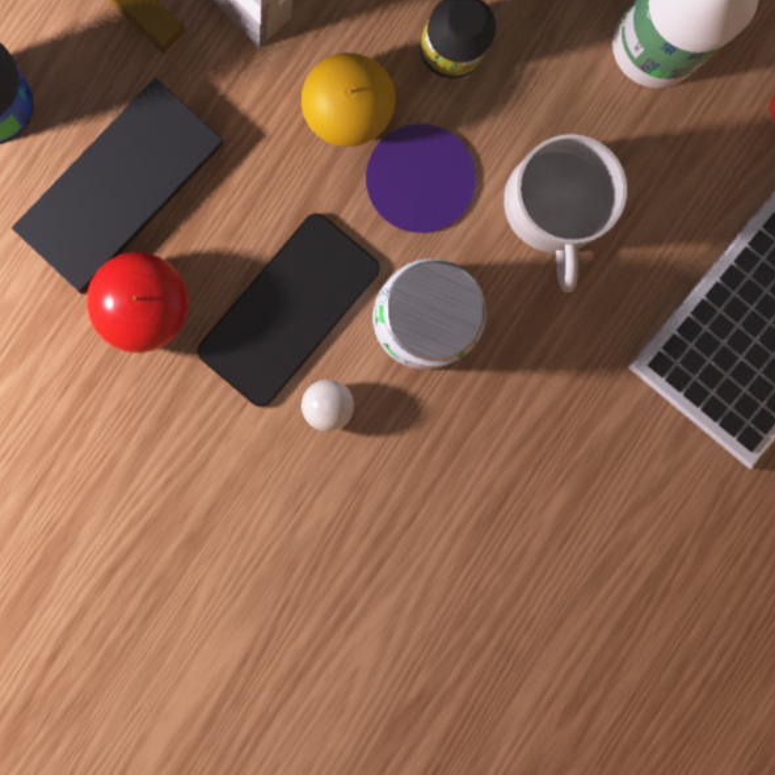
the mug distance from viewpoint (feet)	5.4
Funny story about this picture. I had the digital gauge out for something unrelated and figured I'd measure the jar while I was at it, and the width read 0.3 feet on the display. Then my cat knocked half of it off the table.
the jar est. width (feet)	0.3
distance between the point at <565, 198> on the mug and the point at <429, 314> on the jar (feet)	0.6
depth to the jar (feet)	5.2
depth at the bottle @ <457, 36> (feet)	5.2
